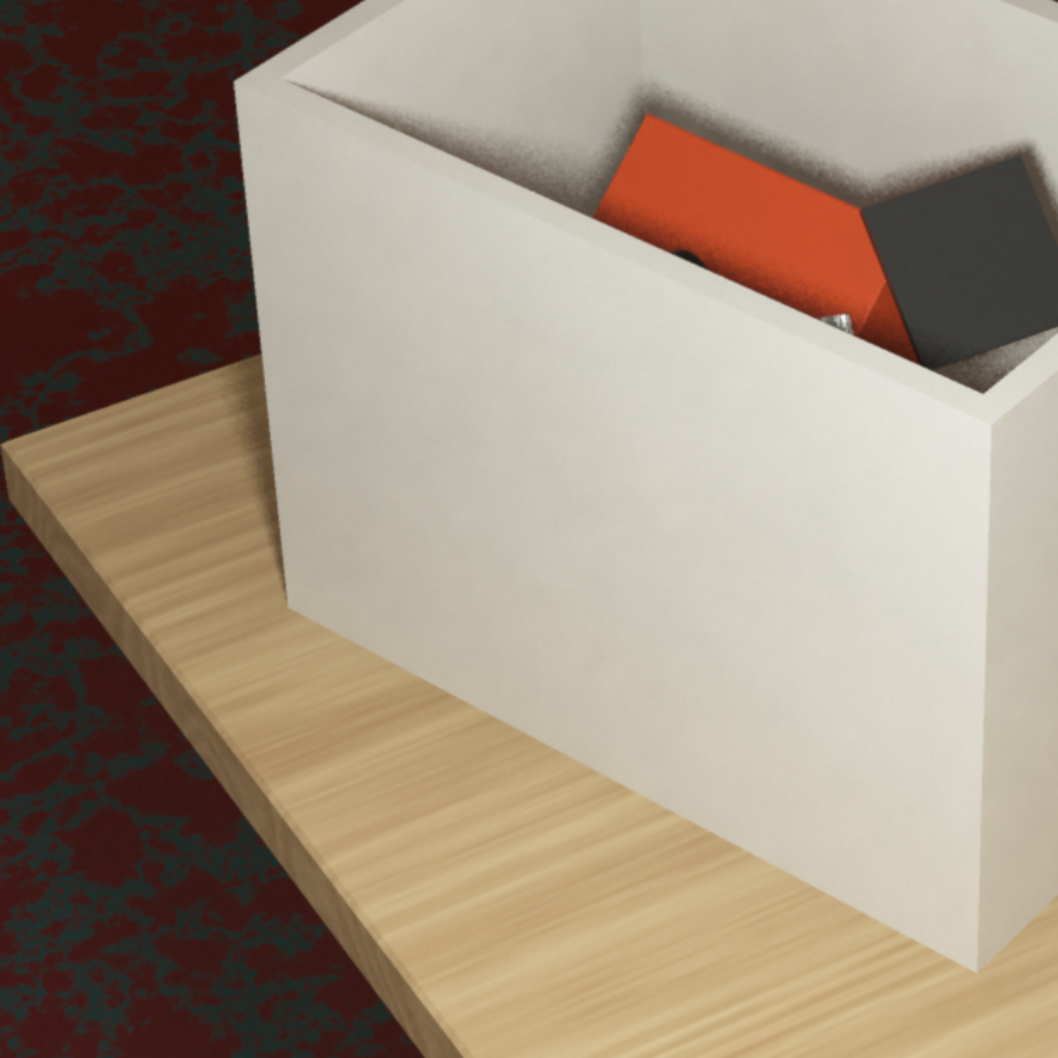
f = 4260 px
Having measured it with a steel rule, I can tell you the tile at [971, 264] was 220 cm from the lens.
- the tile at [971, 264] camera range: 220 cm.
